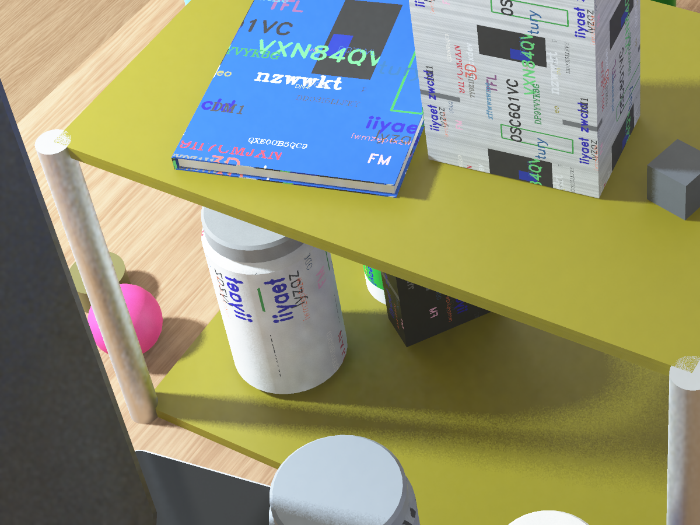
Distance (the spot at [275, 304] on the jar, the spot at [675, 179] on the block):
30 cm
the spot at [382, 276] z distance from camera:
111.5 cm
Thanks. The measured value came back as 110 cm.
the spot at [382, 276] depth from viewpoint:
110 cm
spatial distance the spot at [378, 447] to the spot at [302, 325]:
17.4 cm
